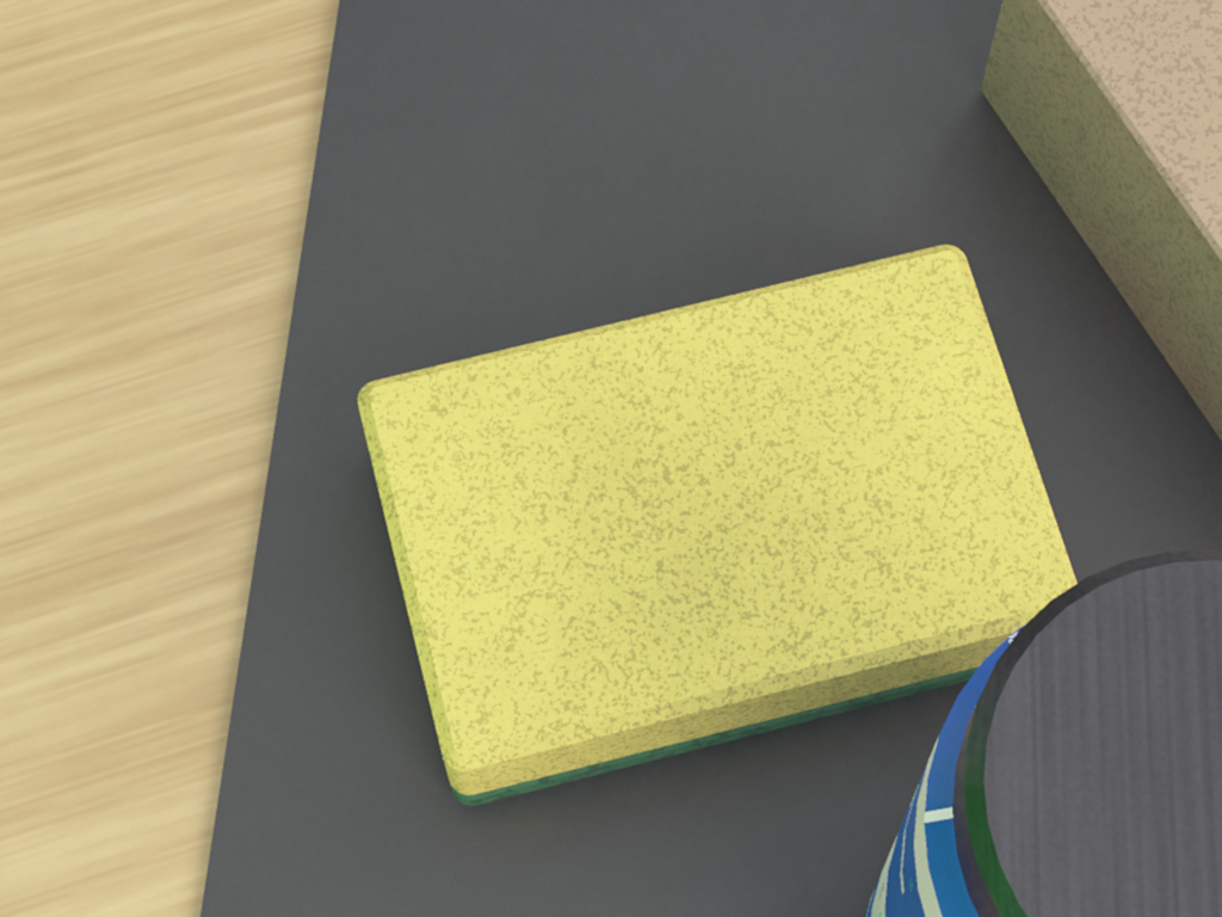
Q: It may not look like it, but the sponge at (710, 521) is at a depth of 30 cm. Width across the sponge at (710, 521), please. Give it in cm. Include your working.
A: Distance = 30.0 cm (as stated)
Endpoints: (670, 310), (774, 729)
Size in the image = sqrt((774 - 670)**2 + (729 - 310)**2) = 432 px
Focal length ~ 2590 px
Actual size = distance * size in the image / focal length = 30.0 * 432 / 2590 = 5.0 cm
